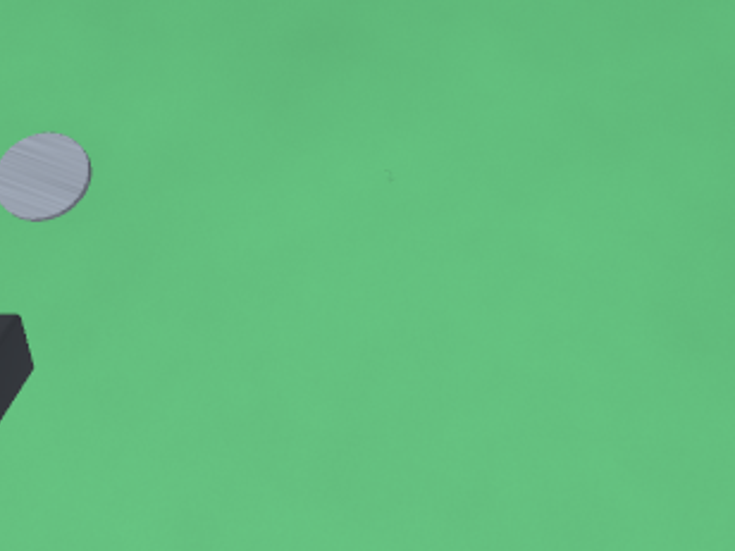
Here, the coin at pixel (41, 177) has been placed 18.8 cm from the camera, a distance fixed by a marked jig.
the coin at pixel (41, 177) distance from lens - 18.8 cm
